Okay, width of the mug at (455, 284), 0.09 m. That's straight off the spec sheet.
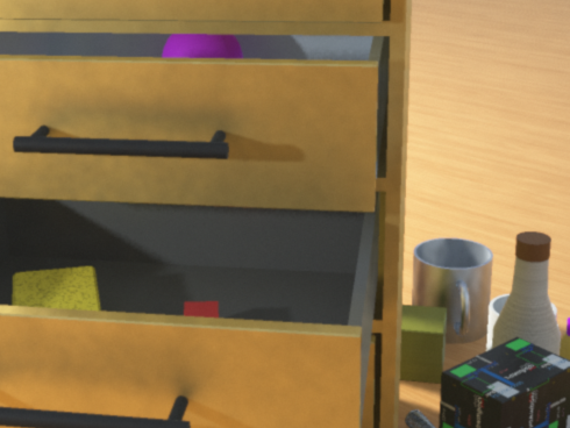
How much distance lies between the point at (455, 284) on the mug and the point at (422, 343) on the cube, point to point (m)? 0.11 m
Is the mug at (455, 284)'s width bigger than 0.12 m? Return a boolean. false
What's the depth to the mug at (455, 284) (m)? 1.34 m
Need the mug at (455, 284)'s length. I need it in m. 0.13 m
